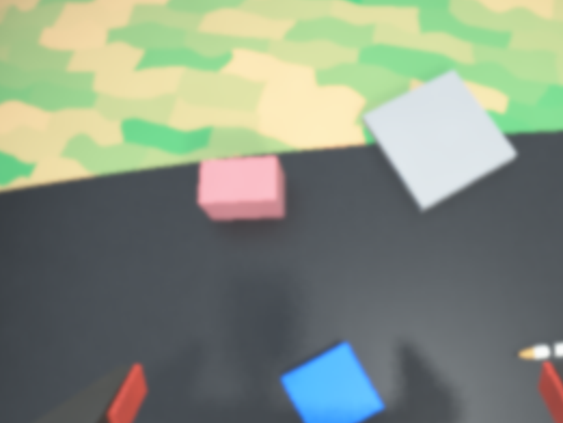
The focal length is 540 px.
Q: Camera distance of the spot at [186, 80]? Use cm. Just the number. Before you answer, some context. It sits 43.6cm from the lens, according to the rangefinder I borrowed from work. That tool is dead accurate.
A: 43.6
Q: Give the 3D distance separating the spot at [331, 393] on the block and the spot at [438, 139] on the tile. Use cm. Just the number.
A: 19.6
